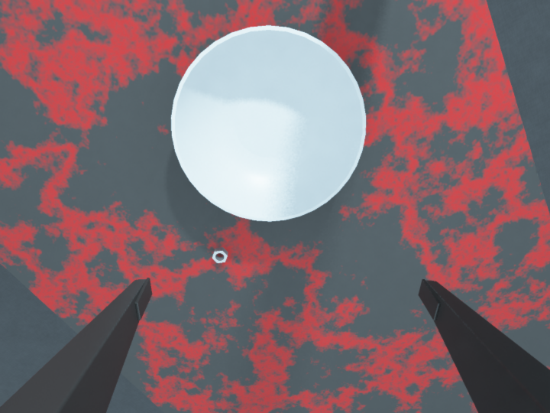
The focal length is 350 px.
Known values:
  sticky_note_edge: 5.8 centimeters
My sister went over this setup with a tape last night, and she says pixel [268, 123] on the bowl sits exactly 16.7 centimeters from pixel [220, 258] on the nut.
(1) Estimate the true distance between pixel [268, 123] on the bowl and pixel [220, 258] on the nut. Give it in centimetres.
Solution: It's 16.7 centimeters.
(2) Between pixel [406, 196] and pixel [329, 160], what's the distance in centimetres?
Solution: It comes to 10.8 centimeters.
